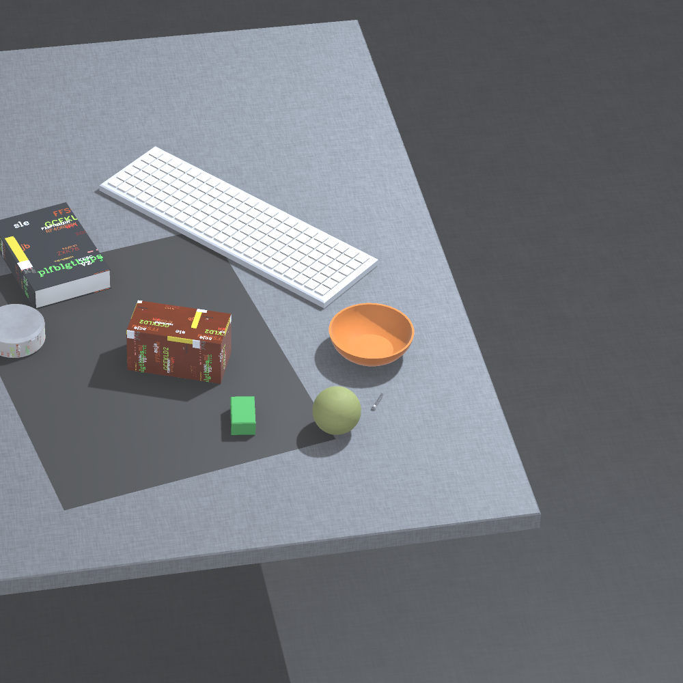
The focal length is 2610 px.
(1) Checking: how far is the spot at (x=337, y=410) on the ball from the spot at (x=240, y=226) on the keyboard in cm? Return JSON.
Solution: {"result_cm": 47}
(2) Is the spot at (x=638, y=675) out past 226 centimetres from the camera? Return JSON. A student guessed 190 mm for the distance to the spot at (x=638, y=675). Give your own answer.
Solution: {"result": true}
